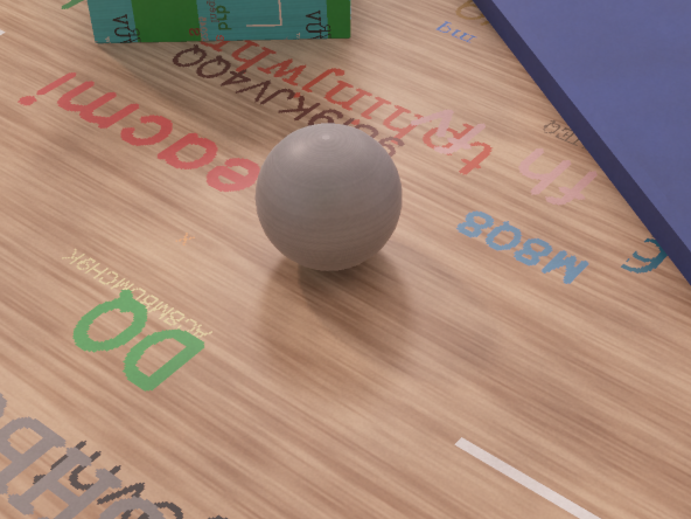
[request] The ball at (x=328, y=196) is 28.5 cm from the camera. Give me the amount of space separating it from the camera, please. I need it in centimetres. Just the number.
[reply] 28.5
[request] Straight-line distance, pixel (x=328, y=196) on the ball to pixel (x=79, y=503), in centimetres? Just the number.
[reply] 8.9
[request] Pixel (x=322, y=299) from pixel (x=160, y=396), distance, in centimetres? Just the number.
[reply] 4.9
